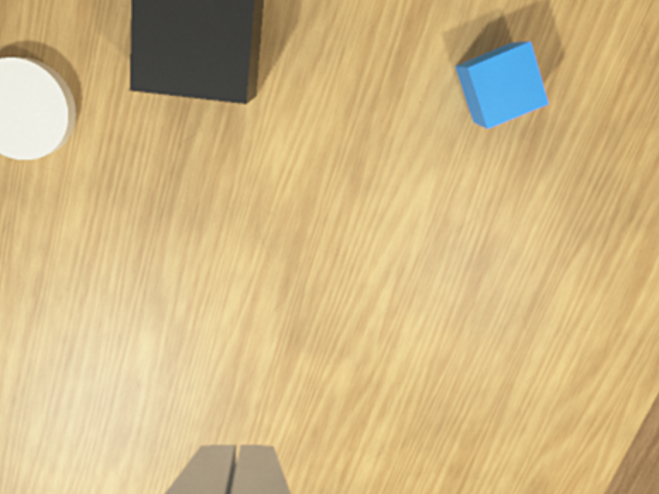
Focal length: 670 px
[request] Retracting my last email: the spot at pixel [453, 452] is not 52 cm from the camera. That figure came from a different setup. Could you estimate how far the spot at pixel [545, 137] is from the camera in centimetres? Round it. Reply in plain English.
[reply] Roughly 38 cm from the viewpoint.
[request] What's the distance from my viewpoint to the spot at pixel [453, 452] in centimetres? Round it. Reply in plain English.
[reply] Close to 44 cm.
